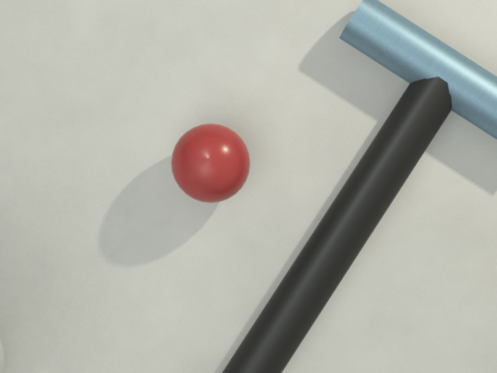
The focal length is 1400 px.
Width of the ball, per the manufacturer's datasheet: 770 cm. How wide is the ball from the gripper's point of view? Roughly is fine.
That 770 cm doesn't fit this picture. I'd estimate 4 cm.
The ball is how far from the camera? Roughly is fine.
It's roughly 68 cm from the lens.
